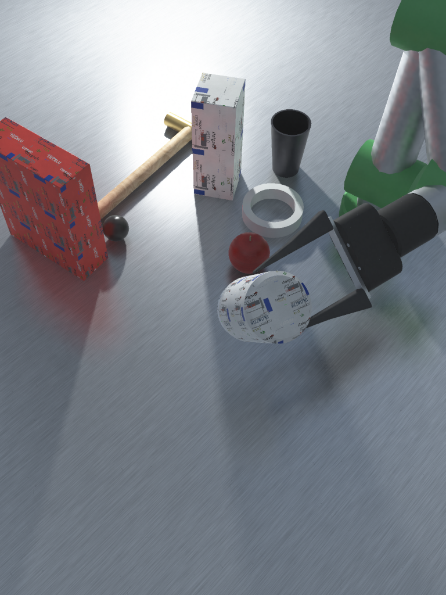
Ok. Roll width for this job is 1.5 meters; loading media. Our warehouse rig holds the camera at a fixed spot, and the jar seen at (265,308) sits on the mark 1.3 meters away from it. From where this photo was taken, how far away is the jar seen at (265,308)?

1.3 meters

